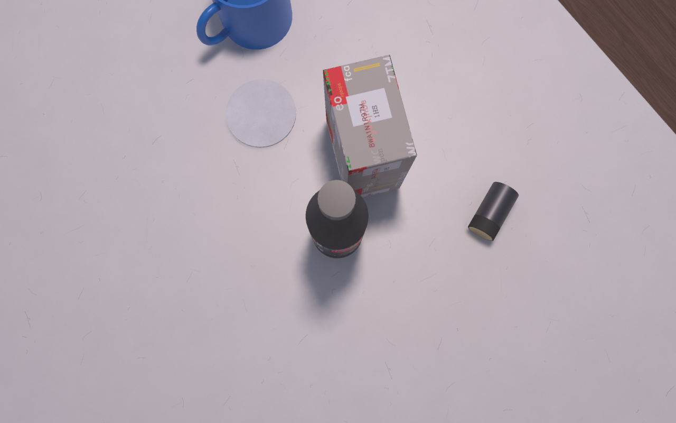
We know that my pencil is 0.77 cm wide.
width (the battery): 3 cm
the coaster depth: 71 cm
